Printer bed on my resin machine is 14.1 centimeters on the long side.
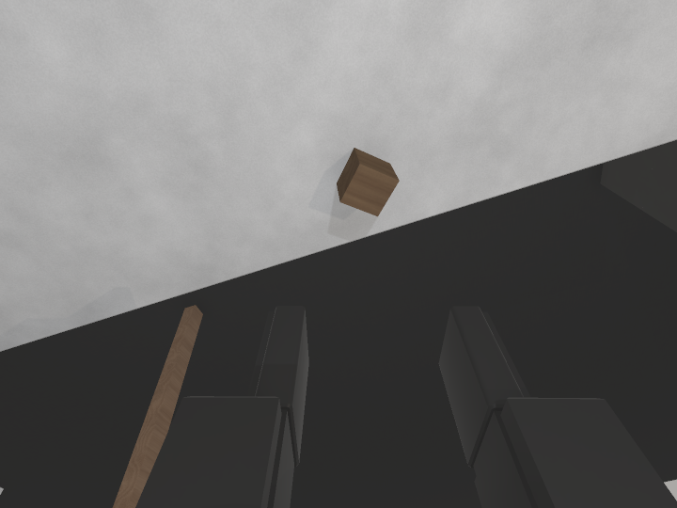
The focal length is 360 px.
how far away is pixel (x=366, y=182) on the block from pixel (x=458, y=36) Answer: Between pixel (x=366, y=182) on the block and pixel (x=458, y=36), the distance is 8.2 centimeters.
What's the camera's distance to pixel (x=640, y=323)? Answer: The z-distance from the camera to pixel (x=640, y=323) is 183.2 centimeters.
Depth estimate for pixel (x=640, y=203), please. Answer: Pixel (x=640, y=203) has a depth from the camera of 115.3 centimeters.
